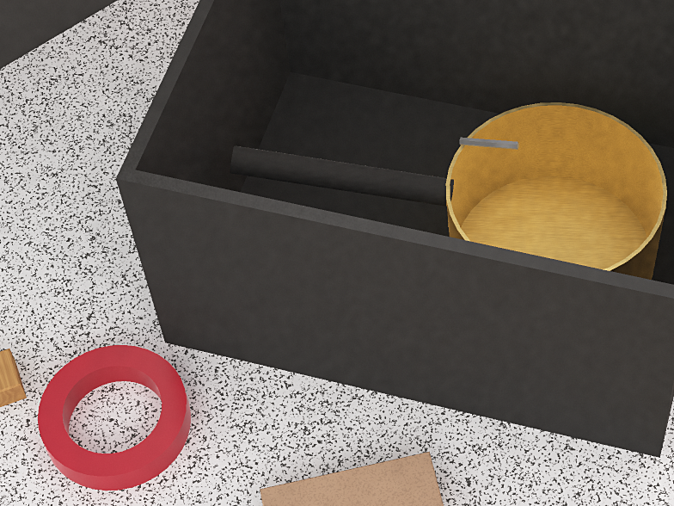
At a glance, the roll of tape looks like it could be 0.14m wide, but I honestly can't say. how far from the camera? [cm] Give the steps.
Real span: about 11.2 cm
Endpoints: (43, 441), (186, 394)
Apparent span = sqrt((186 - 43)^2 + (441 - 394)^2) = 151 px
Focal length: about 1710 px
Distance = focal length * real span / apparent span = 1710 * 11.2 / 151 = 126.8 cm
